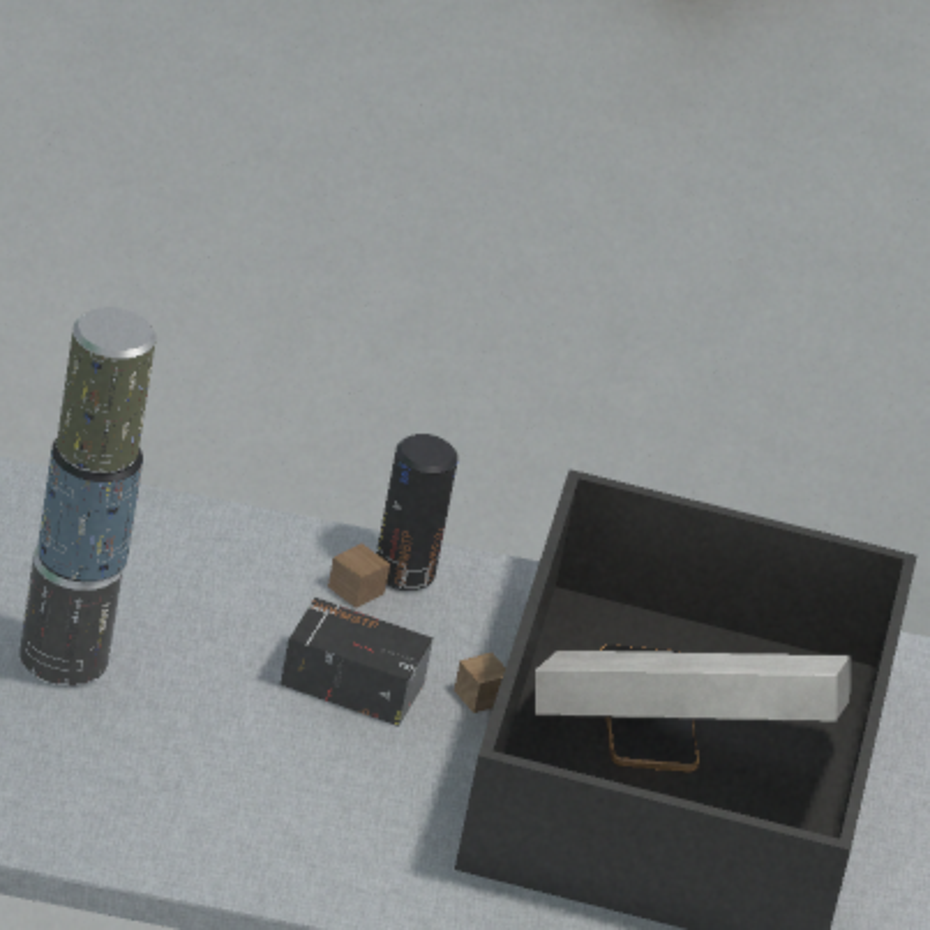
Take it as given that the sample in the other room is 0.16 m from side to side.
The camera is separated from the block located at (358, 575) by 4.74 m.
